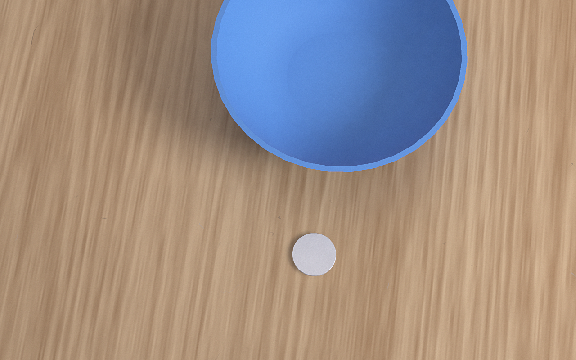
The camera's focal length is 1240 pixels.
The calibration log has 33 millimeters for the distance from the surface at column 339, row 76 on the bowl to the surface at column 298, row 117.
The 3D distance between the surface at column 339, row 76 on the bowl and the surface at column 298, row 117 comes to 33 millimeters.
